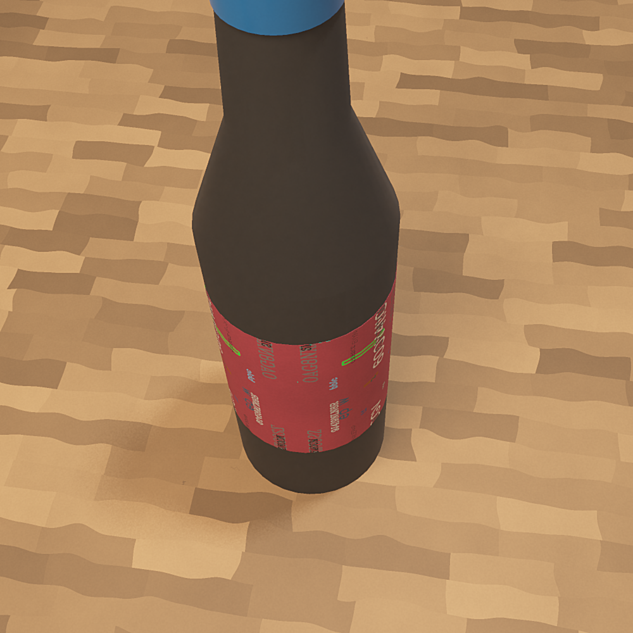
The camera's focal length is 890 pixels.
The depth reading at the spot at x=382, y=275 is 25.1 cm.
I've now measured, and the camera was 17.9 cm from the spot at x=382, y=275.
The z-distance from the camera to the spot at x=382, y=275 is 17.9 cm.
